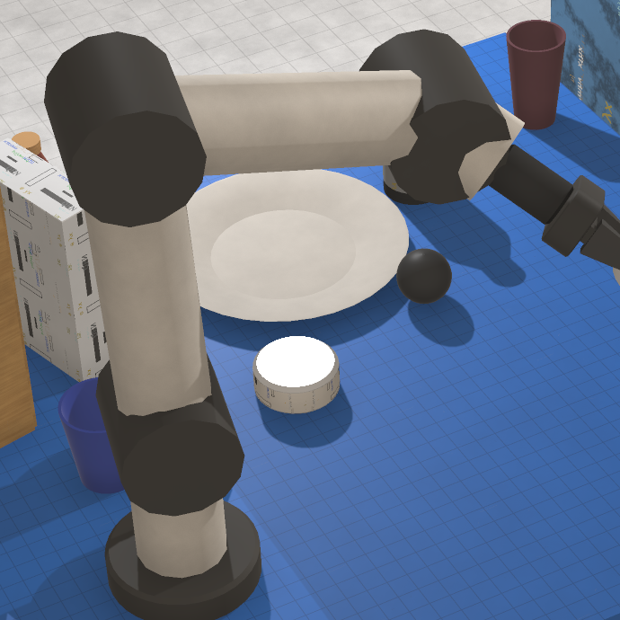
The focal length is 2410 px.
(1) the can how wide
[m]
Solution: 0.08 m
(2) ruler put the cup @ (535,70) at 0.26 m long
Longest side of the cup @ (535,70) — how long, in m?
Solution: 0.26 m
